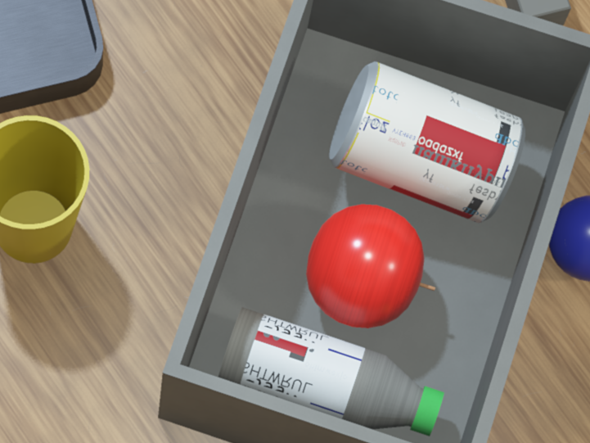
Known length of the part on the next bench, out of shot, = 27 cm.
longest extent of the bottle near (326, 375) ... 14 cm
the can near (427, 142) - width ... 7 cm
